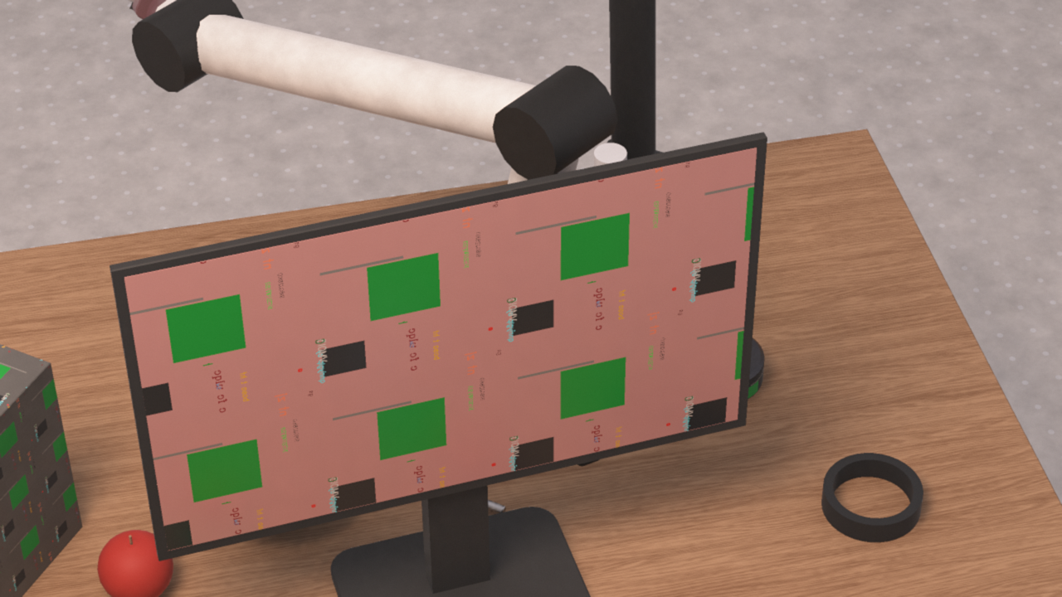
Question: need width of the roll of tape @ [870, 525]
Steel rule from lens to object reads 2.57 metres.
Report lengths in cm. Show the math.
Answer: Distance from the camera = 257.0 cm (as stated)
Endpoints: (822, 491), (921, 503)
Span in pixels = √((921 - 822)² + (503 - 491)²) = 100 px
Focal length ≈ 2420 px
Physical span = distance from the camera · span in pixels / focal length = 257.0 · 100 / 2420 = 10.6 cm
